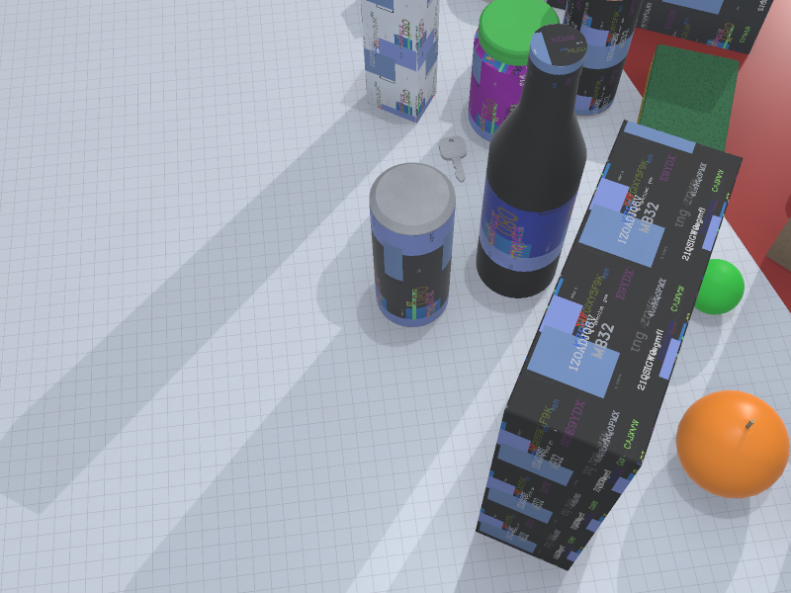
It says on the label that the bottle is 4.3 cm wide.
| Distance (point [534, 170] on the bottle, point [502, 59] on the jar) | 10.7 cm |
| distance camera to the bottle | 41.2 cm |
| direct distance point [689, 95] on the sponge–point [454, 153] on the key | 14 cm |
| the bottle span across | 4.3 cm |
